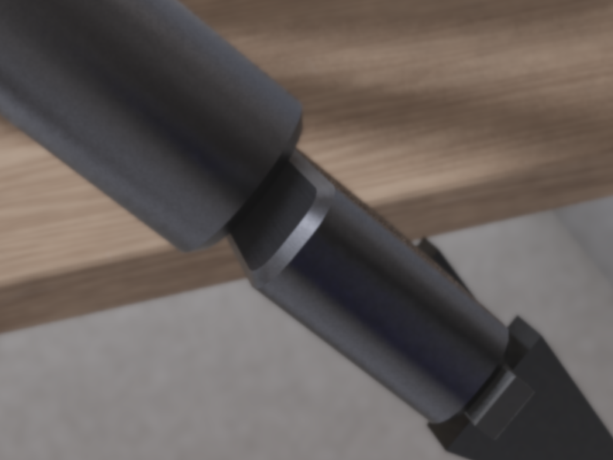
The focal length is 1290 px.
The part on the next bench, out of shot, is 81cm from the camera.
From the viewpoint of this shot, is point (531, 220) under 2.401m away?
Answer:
yes
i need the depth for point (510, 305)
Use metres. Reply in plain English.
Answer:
It's about 1.761m away.
